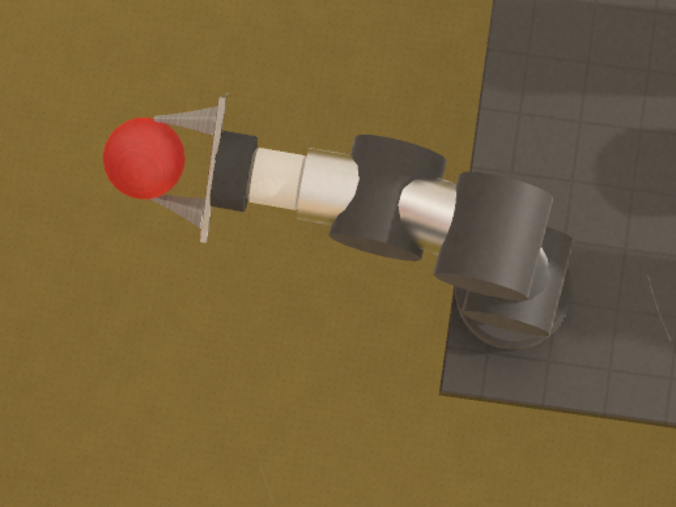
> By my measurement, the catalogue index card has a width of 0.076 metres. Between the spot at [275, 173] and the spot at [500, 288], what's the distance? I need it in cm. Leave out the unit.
21
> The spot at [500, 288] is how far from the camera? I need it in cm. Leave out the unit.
241
